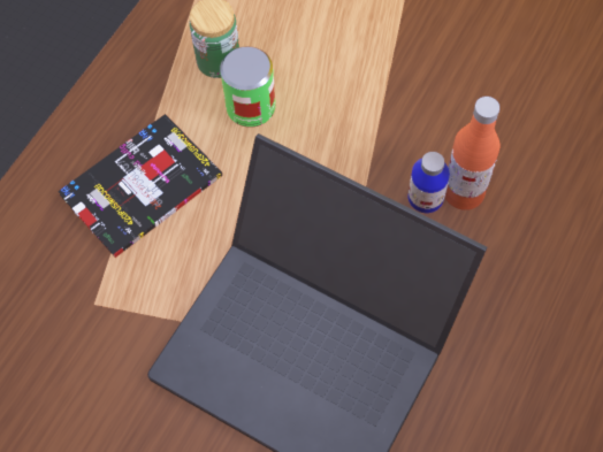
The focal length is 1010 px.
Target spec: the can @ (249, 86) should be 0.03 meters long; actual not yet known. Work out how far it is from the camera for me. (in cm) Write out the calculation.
Physical size: about 12.4 cm
Edge pixels: (243, 46), (253, 127)
Apparent size = sqrt((253 - 243)^2 + (127 - 46)^2) = 82 px
Distance from the camera = focal length * physical size / apparent size = 1010 * 12.4 / 82 = 152.7 cm
